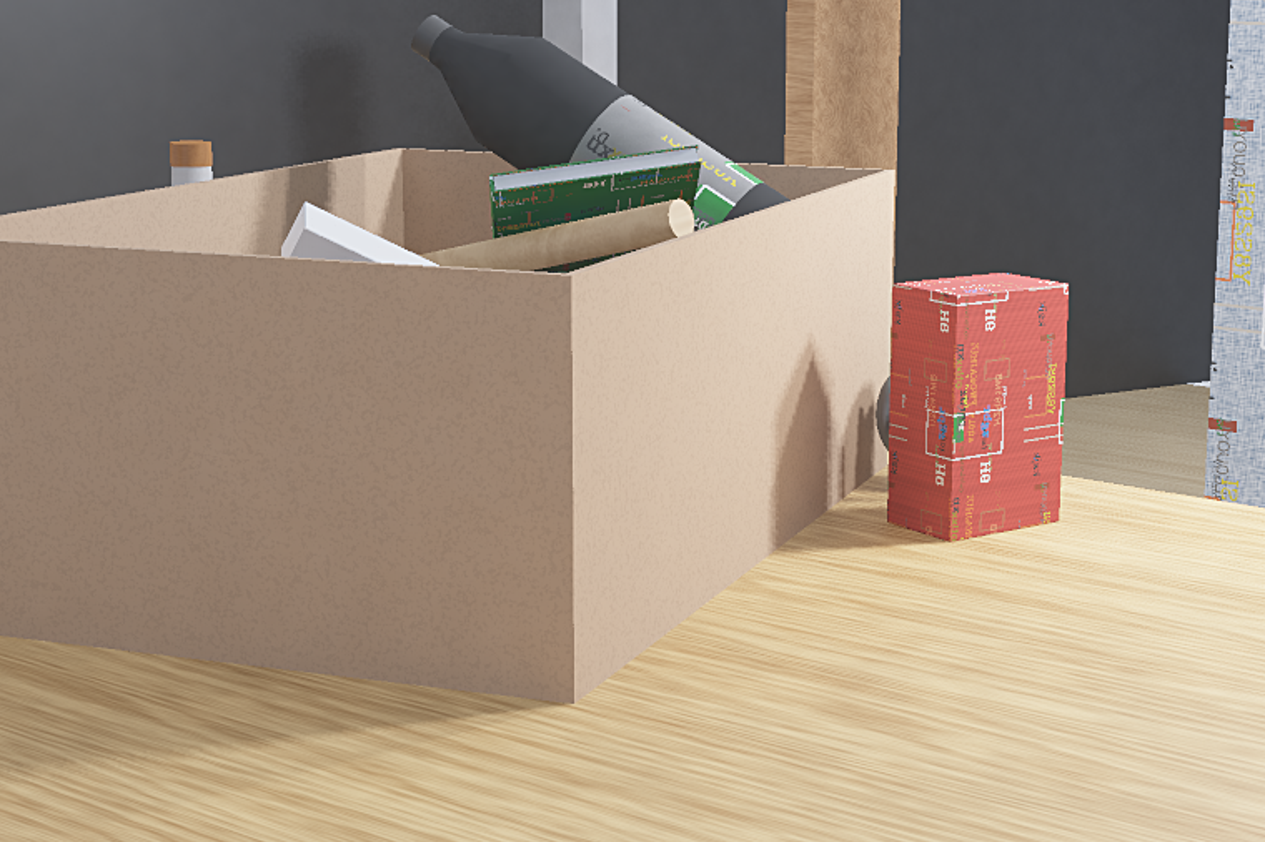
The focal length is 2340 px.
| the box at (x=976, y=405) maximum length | 0.17 m |
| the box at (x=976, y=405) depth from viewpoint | 1.52 m |
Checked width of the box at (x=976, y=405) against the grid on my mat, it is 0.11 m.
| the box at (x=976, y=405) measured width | 0.11 m |
